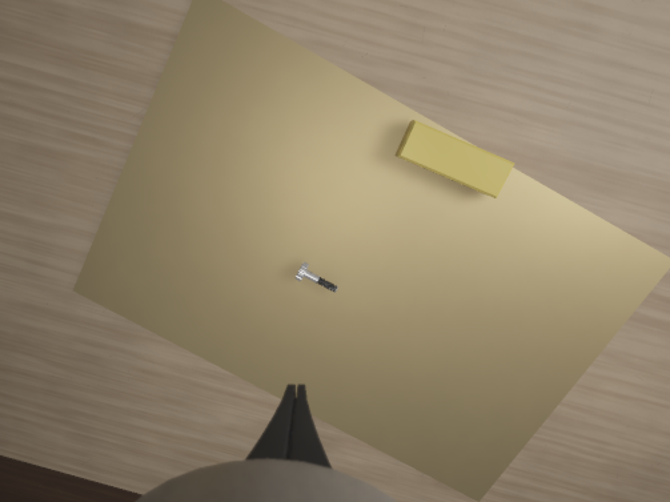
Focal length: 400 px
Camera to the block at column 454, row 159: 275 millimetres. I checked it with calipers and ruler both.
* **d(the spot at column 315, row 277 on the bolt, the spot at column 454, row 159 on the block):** 133 millimetres.
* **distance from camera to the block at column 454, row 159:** 275 millimetres.
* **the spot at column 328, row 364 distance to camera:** 342 millimetres.
